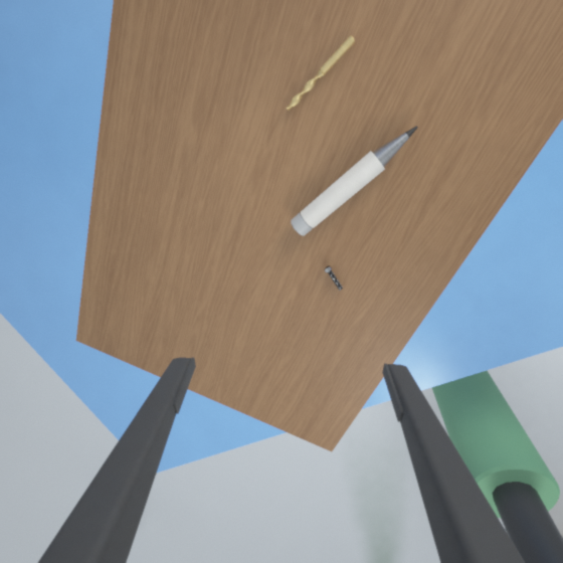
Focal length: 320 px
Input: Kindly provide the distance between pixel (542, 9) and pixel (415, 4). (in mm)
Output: 83 mm
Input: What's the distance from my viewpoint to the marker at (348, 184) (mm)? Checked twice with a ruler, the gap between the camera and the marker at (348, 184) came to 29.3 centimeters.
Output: 293 mm
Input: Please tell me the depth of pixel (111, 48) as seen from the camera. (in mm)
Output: 303 mm
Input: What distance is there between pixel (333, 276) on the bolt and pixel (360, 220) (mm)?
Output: 65 mm
